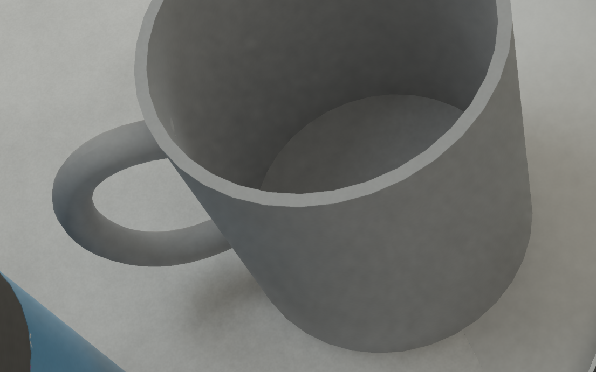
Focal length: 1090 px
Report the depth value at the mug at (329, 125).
33.8 centimetres
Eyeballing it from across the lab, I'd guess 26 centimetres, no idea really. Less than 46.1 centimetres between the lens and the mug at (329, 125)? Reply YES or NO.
YES
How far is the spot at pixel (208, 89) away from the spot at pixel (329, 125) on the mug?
6.2 centimetres
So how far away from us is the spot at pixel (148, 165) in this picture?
35.2 centimetres
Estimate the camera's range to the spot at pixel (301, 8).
29.5 centimetres
